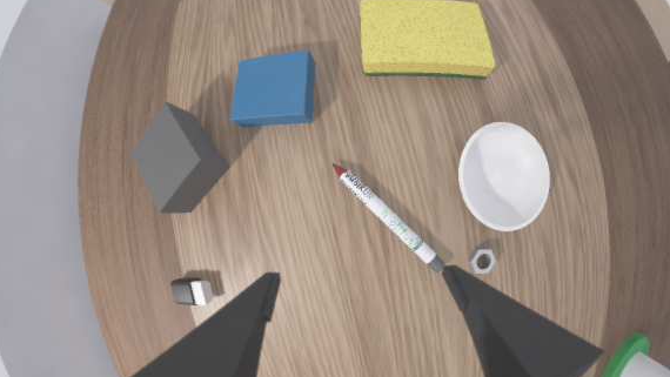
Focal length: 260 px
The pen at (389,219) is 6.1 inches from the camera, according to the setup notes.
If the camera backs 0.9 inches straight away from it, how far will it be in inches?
7
